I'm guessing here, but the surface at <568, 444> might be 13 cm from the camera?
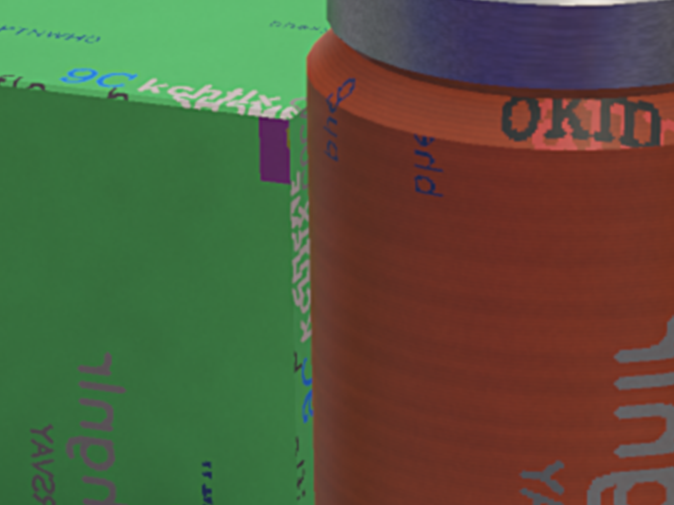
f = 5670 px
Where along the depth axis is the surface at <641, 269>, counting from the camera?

70.9 cm

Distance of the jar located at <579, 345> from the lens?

71.2 cm

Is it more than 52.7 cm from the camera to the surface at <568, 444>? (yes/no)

yes

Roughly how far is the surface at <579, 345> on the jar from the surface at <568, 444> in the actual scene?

1.3 cm

